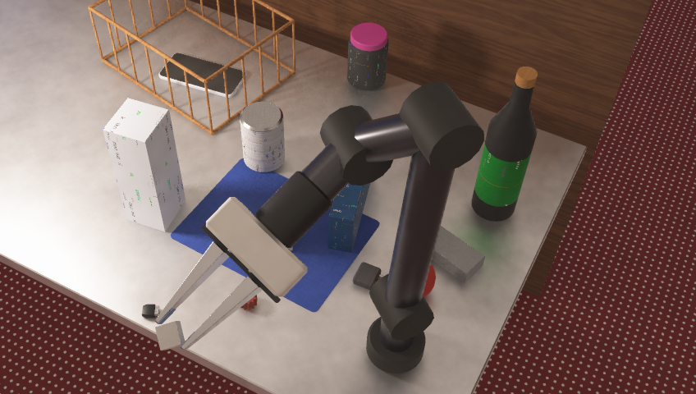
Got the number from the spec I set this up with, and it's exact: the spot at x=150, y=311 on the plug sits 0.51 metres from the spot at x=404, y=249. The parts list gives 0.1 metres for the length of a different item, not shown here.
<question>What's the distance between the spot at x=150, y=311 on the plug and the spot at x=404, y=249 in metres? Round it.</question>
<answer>0.51 metres</answer>
